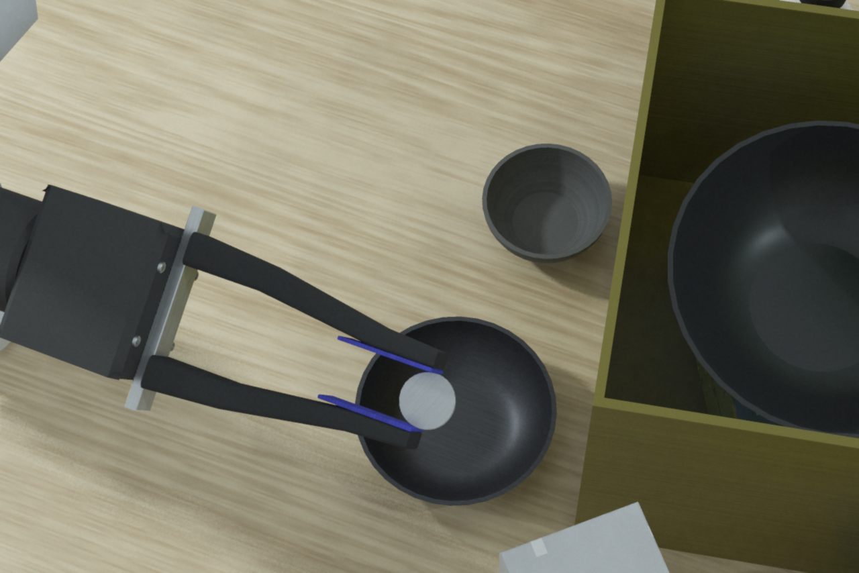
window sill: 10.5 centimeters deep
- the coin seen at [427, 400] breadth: 2.4 centimeters
